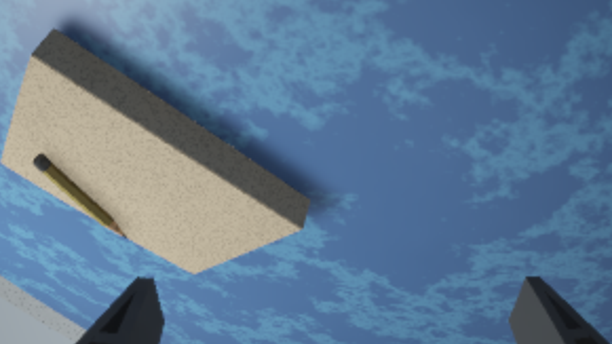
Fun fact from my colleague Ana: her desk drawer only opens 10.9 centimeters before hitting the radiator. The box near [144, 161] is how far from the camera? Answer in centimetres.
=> 24.2 centimeters
